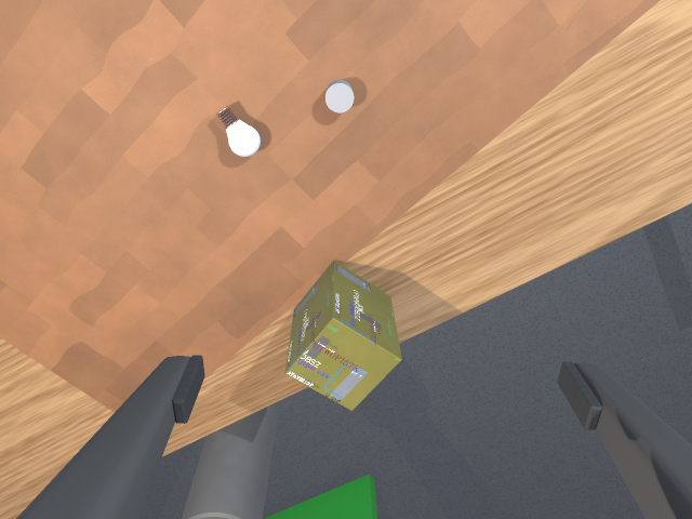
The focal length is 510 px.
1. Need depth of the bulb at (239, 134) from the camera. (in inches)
14.1
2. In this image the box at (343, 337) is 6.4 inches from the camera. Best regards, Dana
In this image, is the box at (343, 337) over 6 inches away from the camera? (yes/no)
Yes
